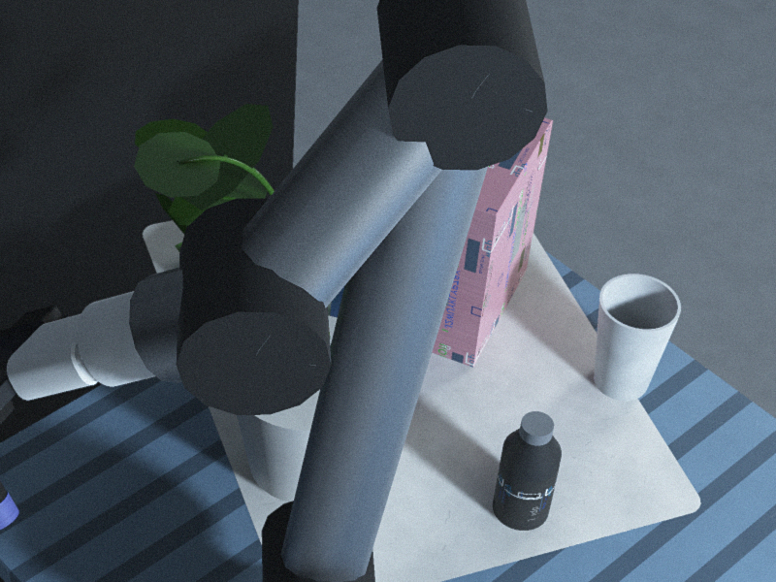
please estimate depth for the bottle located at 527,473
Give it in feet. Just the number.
4.8

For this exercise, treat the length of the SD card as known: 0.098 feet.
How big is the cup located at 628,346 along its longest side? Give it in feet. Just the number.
0.4

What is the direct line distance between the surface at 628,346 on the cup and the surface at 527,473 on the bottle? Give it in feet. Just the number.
0.6

